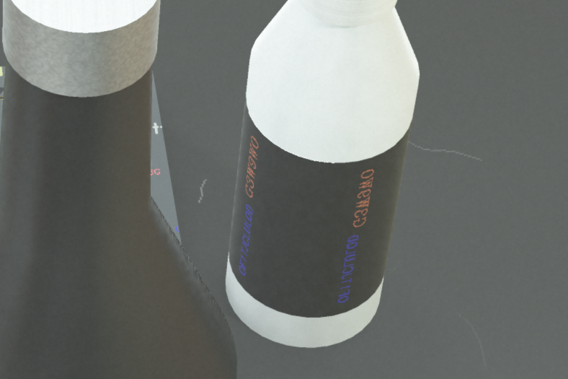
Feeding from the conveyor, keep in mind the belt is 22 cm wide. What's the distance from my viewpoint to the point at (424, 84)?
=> 90.8 cm
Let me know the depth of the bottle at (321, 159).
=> 75.9 cm
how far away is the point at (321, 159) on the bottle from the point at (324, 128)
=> 1.3 cm
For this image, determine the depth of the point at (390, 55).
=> 74.7 cm
